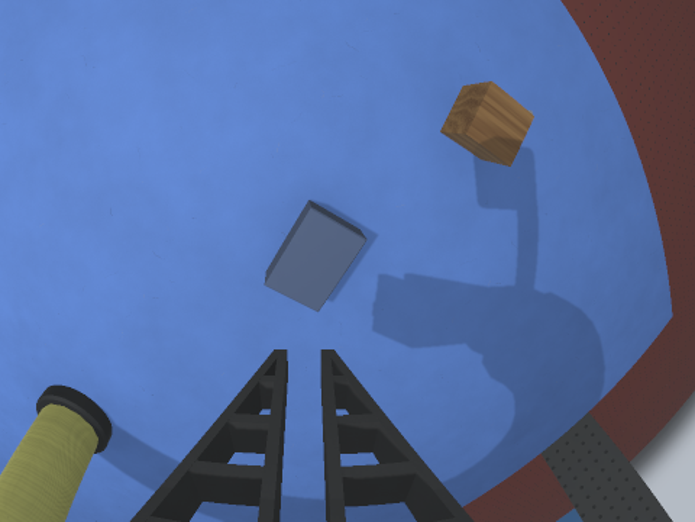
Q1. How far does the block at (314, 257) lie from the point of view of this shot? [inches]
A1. ~8.7 inches

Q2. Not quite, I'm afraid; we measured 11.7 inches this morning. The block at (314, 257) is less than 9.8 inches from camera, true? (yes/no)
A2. no

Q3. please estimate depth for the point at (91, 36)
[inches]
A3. ~8.5 inches

